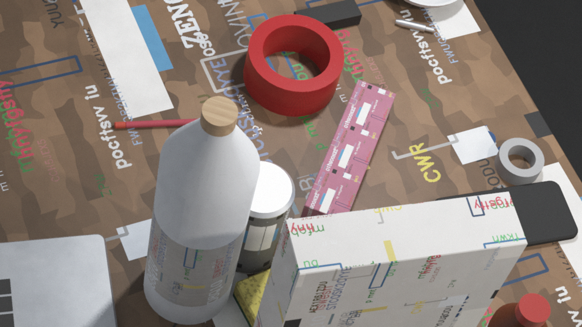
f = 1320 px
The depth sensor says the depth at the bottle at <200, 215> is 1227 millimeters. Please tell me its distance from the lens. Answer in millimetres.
The depth of the bottle at <200, 215> is 1227 millimeters.
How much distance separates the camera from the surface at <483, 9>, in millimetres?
The camera sees the surface at <483, 9> at a depth of 2689 millimeters.
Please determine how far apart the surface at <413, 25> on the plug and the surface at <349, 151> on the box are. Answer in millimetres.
Straight-line distance, the surface at <413, 25> on the plug to the surface at <349, 151> on the box: 243 millimeters.
